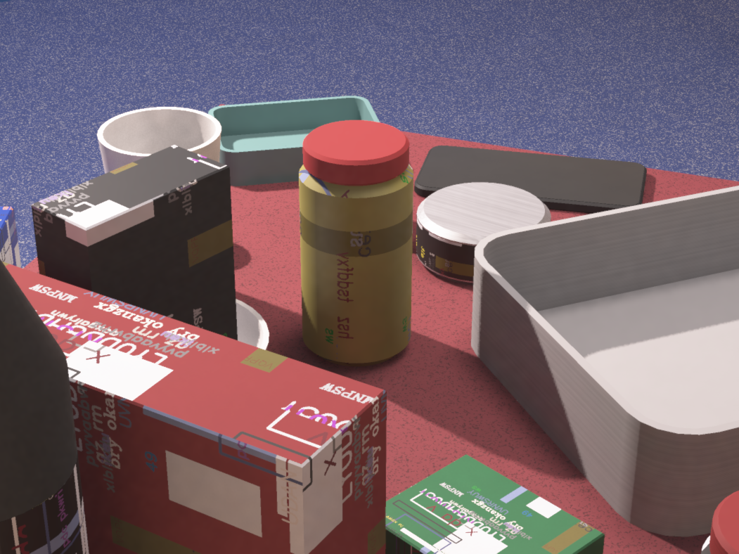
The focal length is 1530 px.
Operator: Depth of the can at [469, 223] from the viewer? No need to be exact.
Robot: 96 cm.
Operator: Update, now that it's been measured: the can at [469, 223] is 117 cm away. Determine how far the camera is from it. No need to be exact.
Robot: 117 cm.
